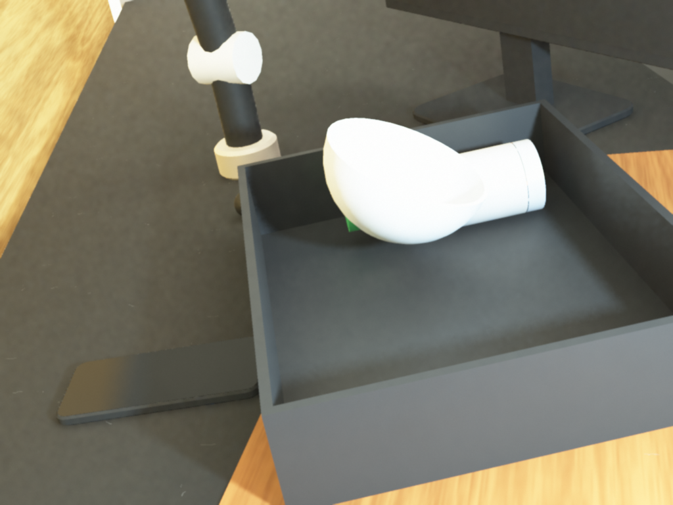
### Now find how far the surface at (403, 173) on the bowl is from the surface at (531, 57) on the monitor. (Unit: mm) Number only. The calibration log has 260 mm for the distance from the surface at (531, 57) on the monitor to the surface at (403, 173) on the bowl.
260

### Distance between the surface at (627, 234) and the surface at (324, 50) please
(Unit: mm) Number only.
714

